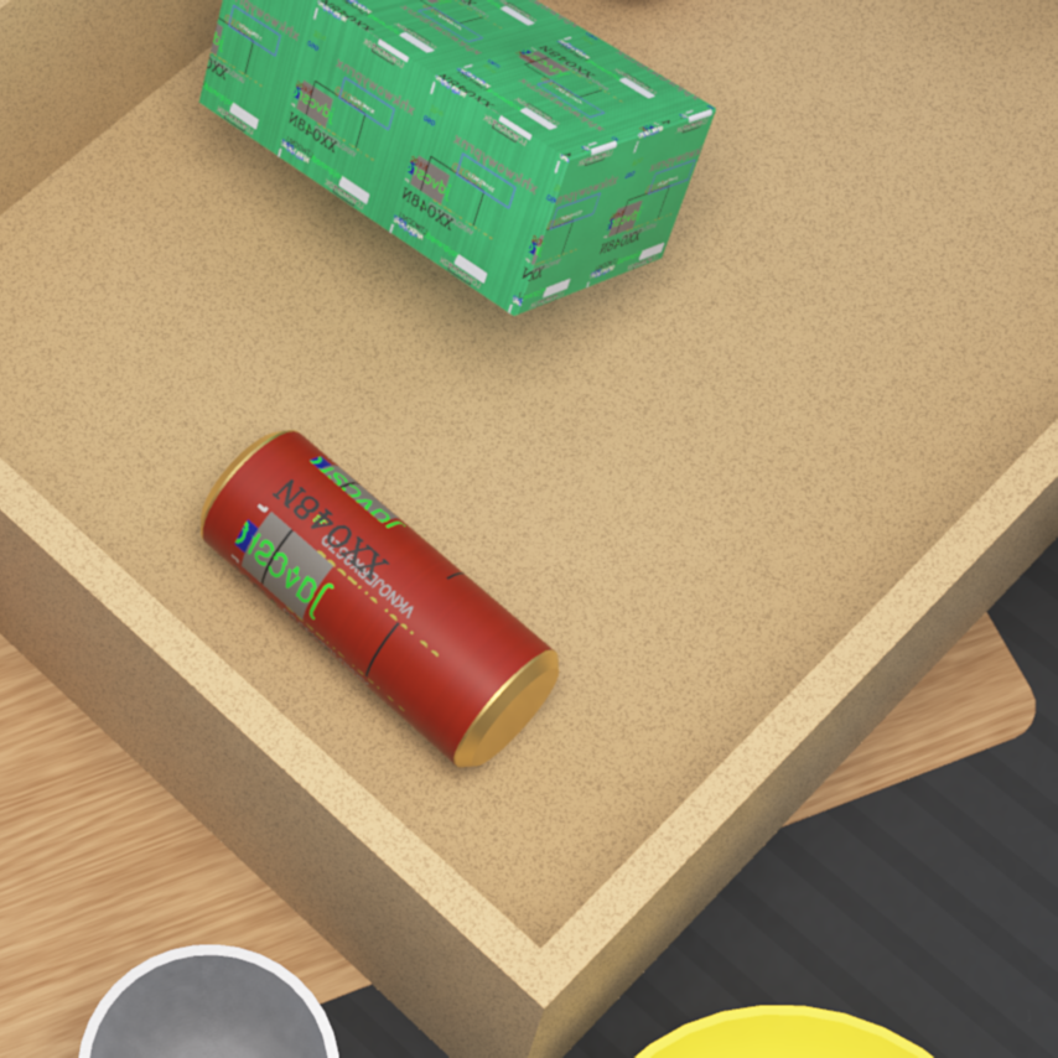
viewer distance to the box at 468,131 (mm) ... 883
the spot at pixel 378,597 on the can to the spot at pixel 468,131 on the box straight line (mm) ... 164
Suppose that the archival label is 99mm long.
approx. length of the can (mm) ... 139
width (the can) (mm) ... 52
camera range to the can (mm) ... 892
